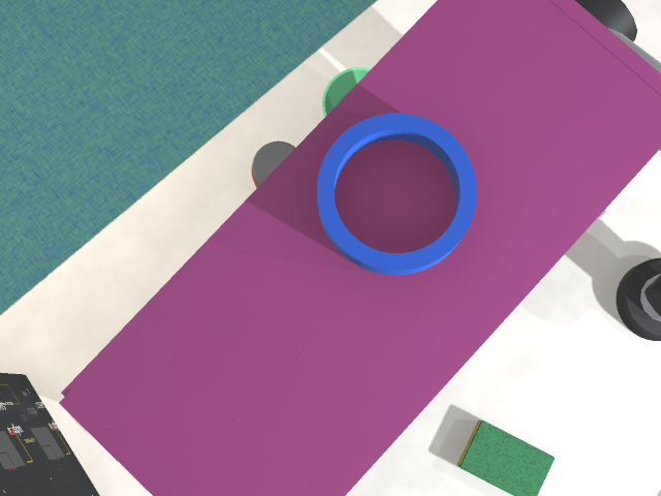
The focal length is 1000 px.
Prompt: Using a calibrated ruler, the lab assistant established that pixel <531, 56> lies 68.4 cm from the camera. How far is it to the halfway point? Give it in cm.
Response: 34.2 cm.

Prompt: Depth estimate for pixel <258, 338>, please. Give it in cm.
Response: 65.8 cm.

